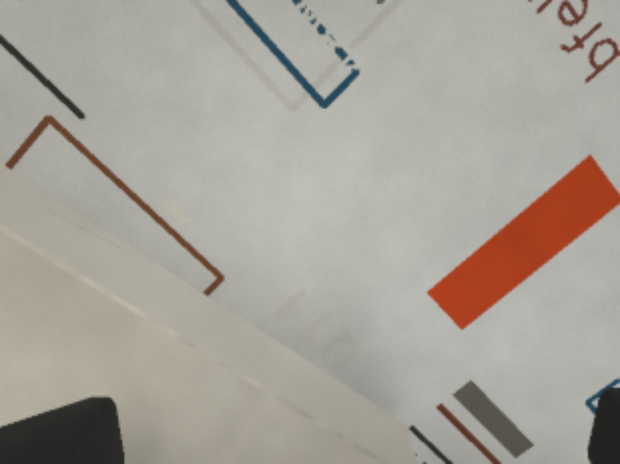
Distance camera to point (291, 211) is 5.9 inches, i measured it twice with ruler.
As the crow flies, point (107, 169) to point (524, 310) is 4.6 inches.
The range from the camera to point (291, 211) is 5.9 inches.
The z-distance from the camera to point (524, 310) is 6.2 inches.
